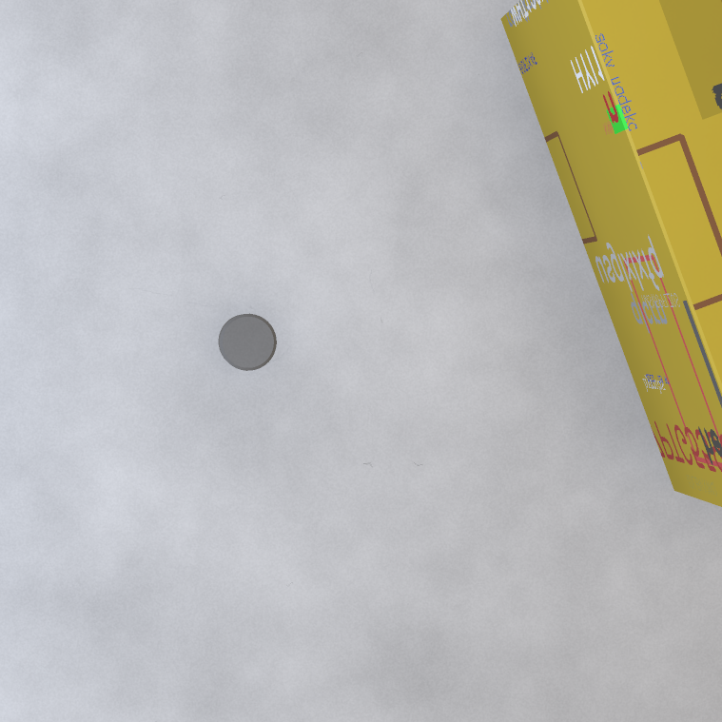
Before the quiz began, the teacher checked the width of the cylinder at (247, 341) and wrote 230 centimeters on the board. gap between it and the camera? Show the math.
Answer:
230 centimeters can't be right, so I'll go by the picture.
Physical size ≈ 1.9 cm
Edges: (219, 342), (276, 342)
Size in the image = 276 - 219 = 57 px
Focal length ≈ 1670 px
Depth = focal length · physical size / size in the image = 1670 · 1.9 / 57 = 55.7 cm
